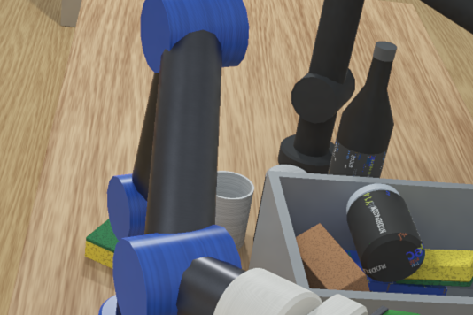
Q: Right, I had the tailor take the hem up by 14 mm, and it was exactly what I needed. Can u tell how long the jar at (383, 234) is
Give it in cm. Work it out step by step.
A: Distance ~ 119.9 cm
Endpoints: (368, 185), (400, 279)
Size in pixels = sqrt((400 - 368)**2 + (279 - 185)**2) = 99 px
Focal length ~ 960 px
Real size = distance * size in pixels / focal length = 119.9 * 99 / 960 = 12.4 cm
